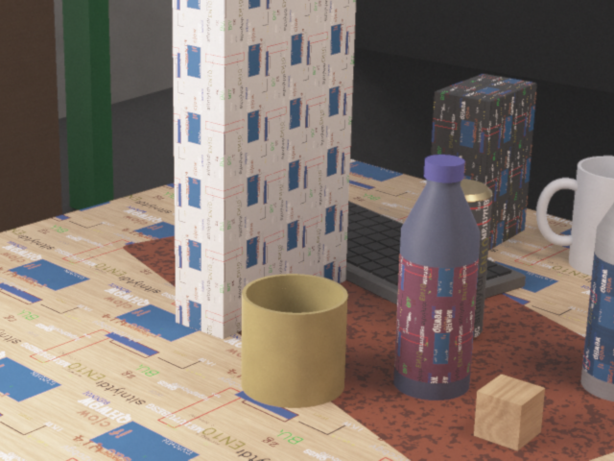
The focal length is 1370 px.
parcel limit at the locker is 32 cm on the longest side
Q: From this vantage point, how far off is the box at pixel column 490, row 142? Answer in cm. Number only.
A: 134
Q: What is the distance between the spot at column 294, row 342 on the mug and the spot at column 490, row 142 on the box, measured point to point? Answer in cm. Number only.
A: 40
